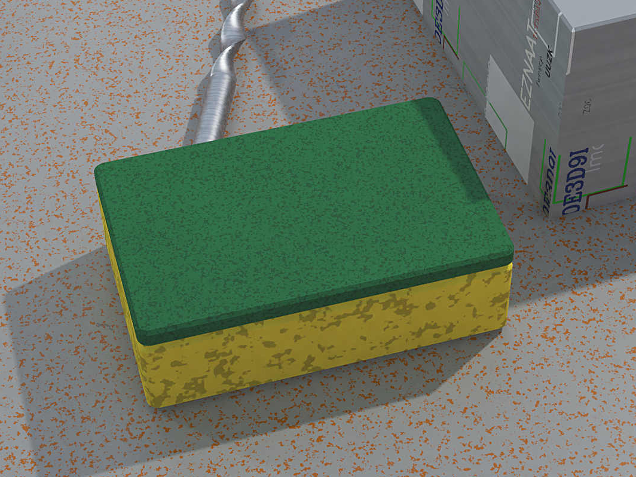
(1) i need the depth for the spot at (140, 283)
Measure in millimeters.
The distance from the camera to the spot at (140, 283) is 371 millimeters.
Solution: 371 millimeters.
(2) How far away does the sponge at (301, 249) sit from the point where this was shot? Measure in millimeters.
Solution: 378 millimeters.
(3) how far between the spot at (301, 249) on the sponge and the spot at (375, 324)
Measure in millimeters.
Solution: 26 millimeters.
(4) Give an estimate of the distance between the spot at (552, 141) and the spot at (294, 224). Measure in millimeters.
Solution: 74 millimeters.
